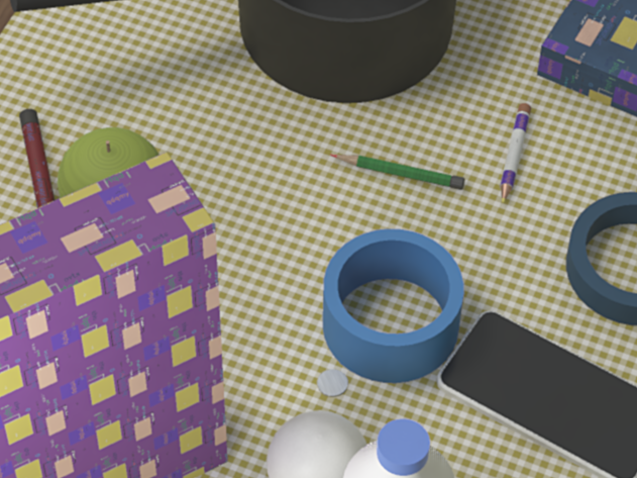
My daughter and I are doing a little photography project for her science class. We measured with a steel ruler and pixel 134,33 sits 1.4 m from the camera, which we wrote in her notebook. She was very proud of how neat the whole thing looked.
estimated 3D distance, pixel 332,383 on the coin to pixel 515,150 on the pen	0.213 m.
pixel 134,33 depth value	1.4 m.
